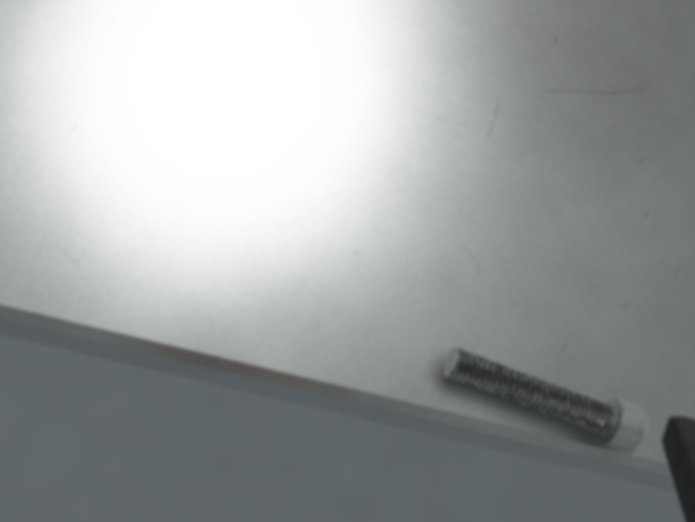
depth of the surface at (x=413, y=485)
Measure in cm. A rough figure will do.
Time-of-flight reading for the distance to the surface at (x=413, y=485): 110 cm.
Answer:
110 cm.
